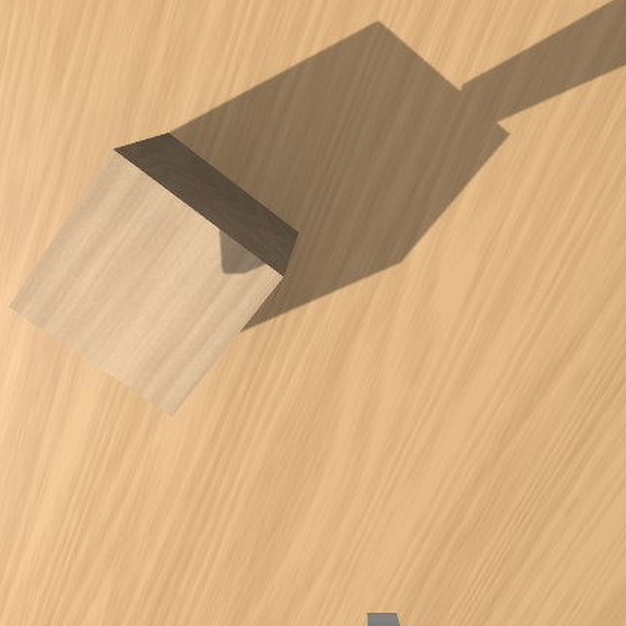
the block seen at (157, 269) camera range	0.126 m
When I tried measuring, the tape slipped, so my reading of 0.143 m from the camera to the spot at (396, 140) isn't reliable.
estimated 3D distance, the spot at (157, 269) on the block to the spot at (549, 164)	0.092 m
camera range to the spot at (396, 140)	0.152 m
